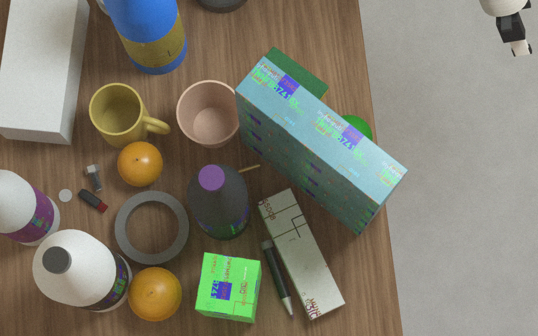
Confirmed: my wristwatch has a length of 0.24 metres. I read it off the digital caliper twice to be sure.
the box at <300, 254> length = 0.18 metres
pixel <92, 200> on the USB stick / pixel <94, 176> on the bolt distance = 0.03 metres
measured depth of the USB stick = 1.46 metres
